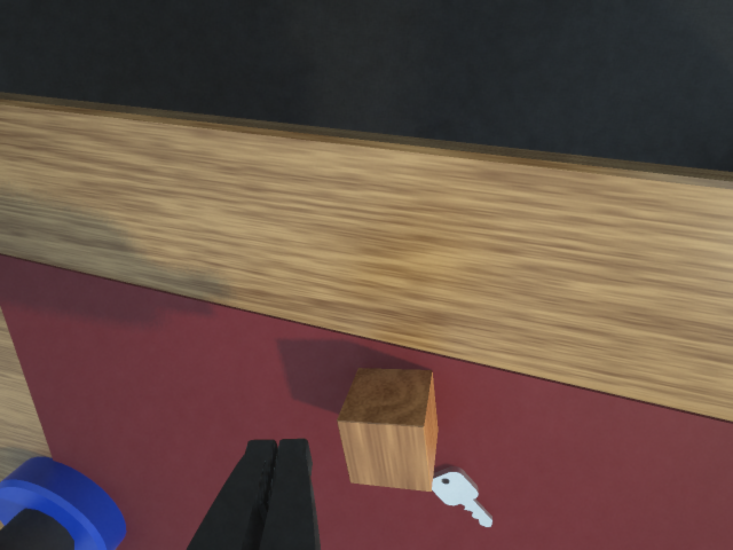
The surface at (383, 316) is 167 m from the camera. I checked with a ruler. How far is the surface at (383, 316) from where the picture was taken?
167 m can't be right. It looks like about 167 mm.

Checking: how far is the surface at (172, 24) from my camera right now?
Approx. 956 mm.

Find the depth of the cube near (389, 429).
Approx. 145 mm.

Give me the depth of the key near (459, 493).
Approx. 191 mm.

